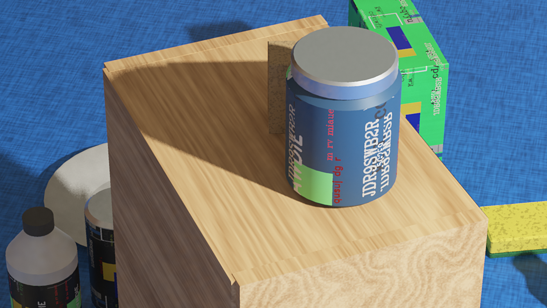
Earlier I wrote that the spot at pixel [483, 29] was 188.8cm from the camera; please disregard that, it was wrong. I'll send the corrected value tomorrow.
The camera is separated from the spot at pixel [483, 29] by 217.4cm.
